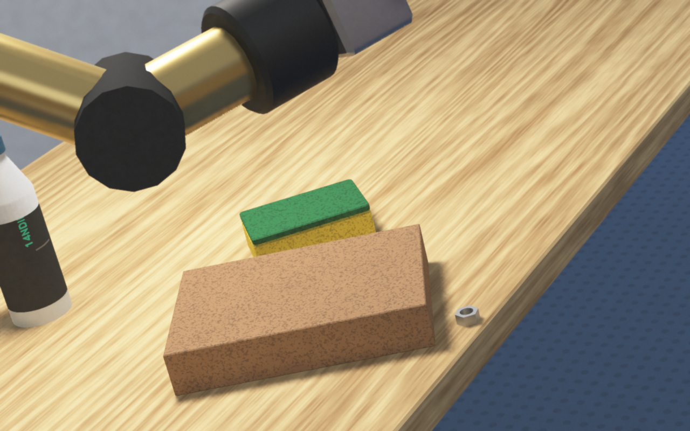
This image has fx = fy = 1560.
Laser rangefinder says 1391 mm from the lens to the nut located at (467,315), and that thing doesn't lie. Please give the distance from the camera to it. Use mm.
1391 millimeters
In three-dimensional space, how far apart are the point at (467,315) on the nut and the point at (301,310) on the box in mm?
About 149 millimeters
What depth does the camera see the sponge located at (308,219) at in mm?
About 1587 millimeters
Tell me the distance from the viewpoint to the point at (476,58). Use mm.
About 2043 millimeters
